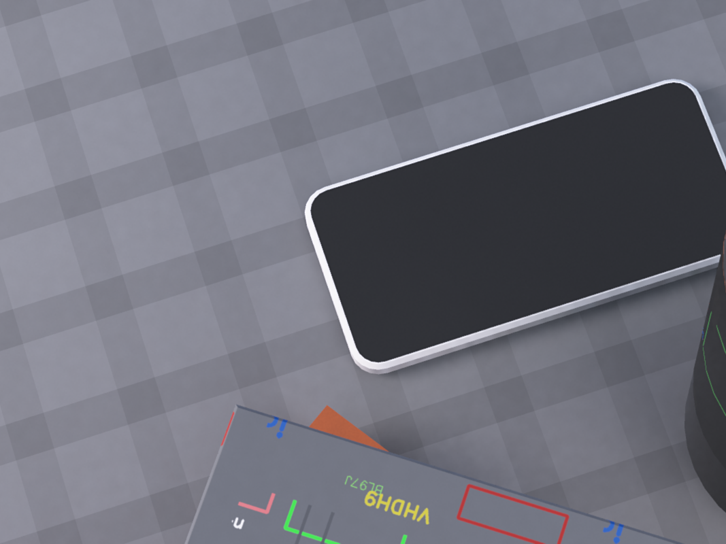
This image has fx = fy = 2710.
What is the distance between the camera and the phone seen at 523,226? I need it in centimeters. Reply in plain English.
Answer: Close to 94.8 centimeters.
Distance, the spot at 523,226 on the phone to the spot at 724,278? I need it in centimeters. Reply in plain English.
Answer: Approximately 17.4 centimeters.
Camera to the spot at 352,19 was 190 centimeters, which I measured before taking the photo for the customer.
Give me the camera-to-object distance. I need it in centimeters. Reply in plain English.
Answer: It's 190 centimeters away.
